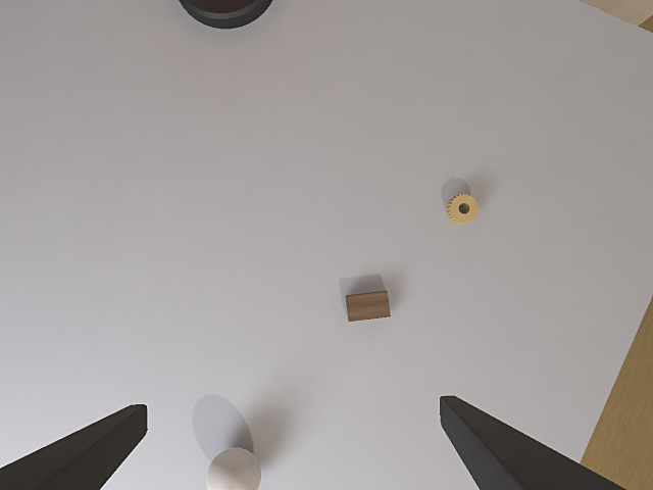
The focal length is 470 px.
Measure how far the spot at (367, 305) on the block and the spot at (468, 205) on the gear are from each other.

11.7 cm

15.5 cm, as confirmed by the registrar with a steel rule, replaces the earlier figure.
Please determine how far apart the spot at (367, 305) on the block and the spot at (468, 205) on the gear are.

15.5 cm

